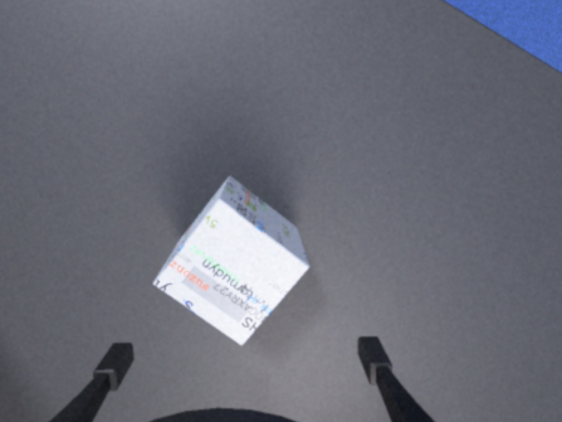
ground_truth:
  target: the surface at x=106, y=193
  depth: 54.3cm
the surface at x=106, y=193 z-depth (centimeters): 54.3
